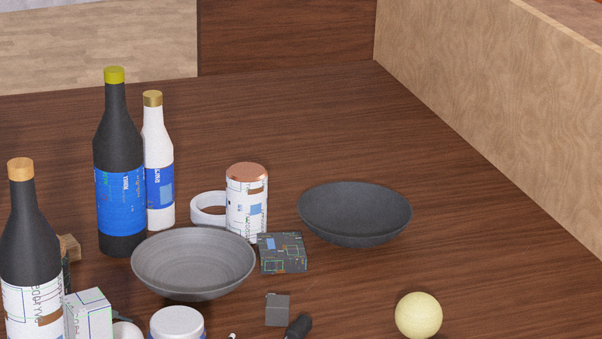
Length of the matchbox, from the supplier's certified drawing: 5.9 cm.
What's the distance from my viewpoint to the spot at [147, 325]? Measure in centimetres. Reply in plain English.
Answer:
The camera is separated from the spot at [147, 325] by 141.5 cm.
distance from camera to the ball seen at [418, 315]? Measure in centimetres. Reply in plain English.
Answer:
In camera coordinates, the ball seen at [418, 315] has a depth of 136.9 cm.
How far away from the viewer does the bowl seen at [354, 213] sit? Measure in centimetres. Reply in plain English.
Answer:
The bowl seen at [354, 213] sits 170.7 cm from the camera.
